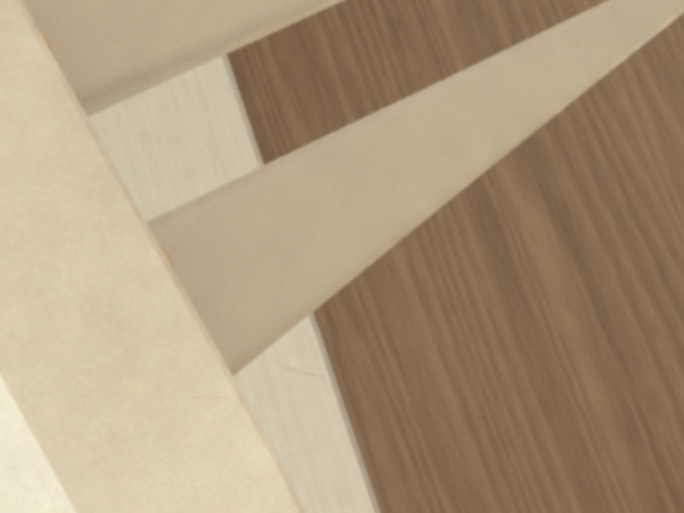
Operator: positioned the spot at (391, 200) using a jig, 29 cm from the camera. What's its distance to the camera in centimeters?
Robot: 29
